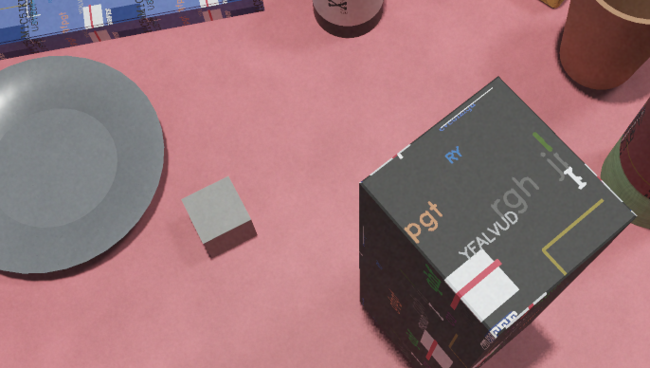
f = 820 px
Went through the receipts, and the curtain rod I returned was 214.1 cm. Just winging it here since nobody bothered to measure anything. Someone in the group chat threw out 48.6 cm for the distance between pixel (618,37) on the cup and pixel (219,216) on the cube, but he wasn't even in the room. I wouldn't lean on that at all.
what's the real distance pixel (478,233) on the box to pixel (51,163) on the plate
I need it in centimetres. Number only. 31.9
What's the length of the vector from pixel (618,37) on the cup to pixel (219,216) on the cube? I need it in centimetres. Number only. 24.5
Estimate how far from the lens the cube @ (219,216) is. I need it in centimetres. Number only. 46.9
